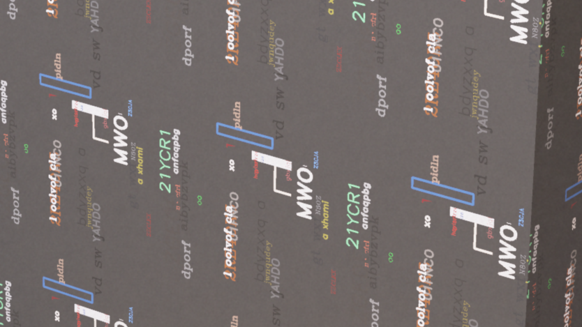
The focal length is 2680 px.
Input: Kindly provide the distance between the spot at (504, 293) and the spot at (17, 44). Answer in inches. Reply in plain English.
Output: 6.9 inches or so.
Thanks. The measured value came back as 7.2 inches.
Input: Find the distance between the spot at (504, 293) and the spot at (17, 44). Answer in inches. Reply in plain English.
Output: It comes to 7.2 inches.
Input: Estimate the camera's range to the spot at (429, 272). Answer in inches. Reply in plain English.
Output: Depth: 30 inches.
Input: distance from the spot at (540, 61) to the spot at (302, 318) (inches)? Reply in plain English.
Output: 4.9 inches
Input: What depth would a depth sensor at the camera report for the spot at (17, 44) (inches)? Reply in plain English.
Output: That's 32.8 inches.
